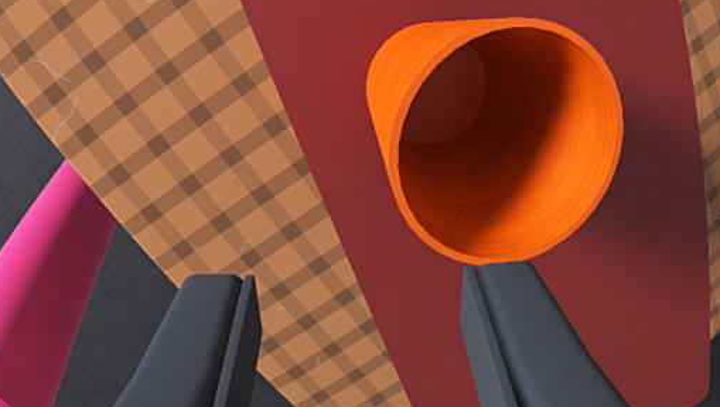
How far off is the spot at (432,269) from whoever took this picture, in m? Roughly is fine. 0.34
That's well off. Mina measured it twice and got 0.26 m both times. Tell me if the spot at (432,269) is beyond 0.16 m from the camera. Yes.
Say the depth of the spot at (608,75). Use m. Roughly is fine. 0.16
